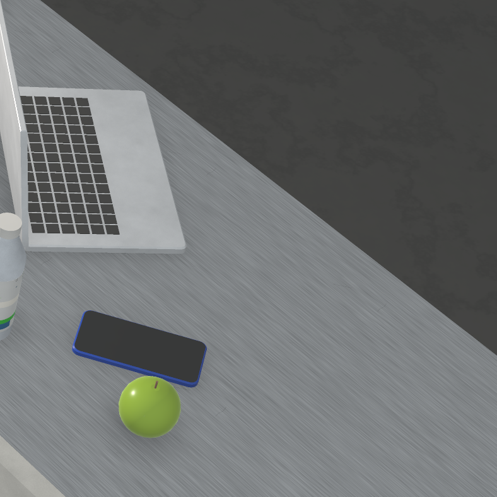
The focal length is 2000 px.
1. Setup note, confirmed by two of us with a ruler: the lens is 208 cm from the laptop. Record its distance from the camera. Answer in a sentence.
The laptop has a depth from the camera of 208 cm.
